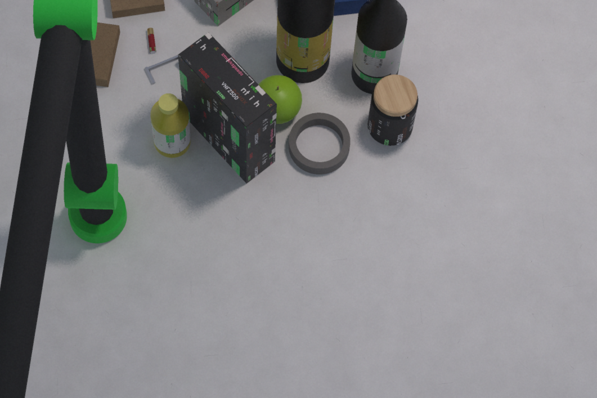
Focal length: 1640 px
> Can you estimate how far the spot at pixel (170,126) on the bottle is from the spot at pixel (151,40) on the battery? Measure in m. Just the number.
0.23
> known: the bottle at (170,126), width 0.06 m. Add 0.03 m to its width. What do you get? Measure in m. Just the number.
0.09
